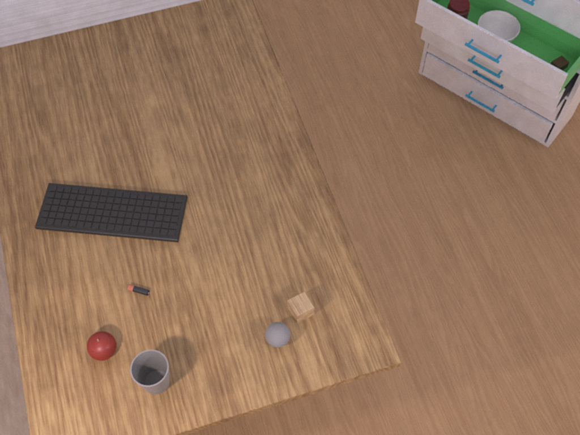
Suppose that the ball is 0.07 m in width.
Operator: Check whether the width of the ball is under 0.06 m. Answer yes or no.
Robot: no
